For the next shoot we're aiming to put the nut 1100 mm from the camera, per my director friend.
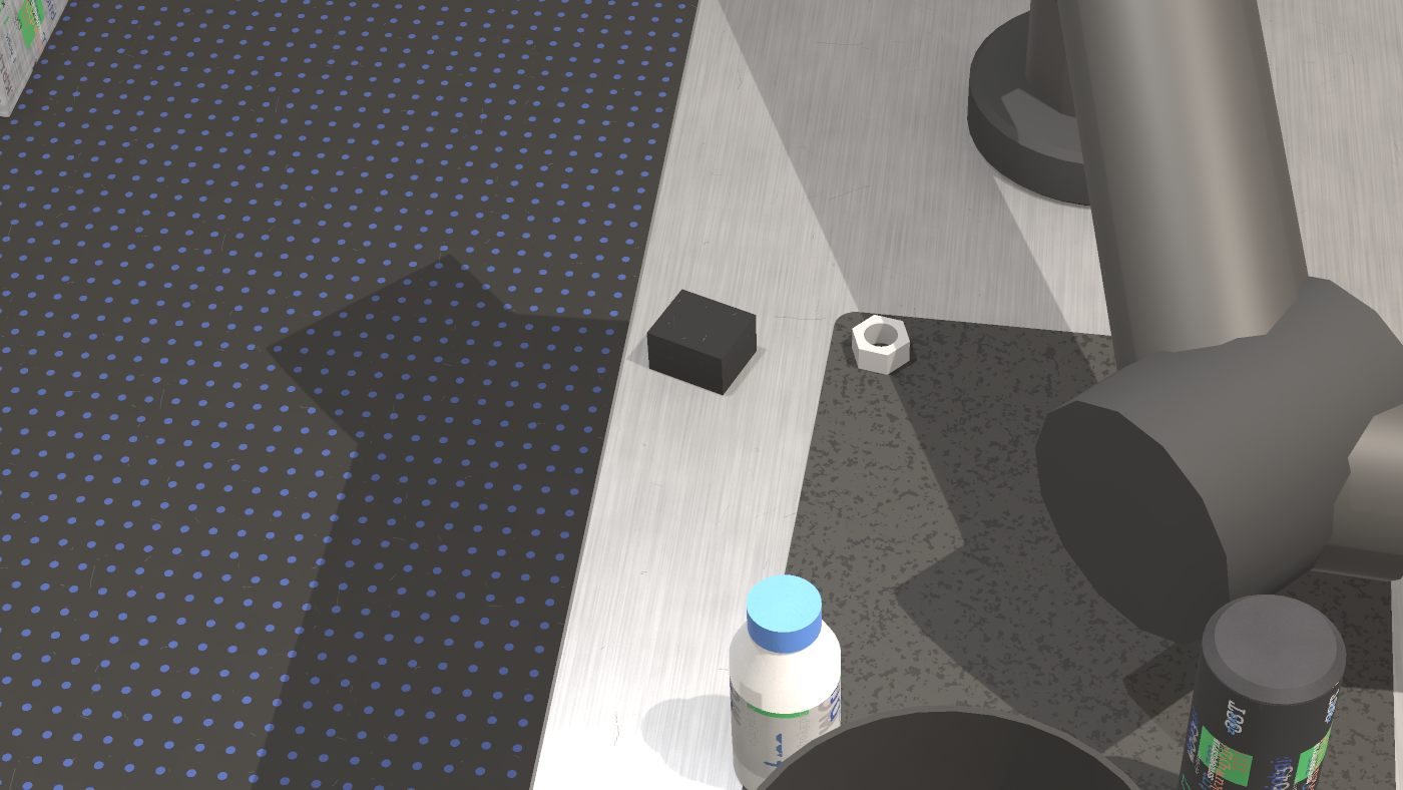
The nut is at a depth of 1253 mm.
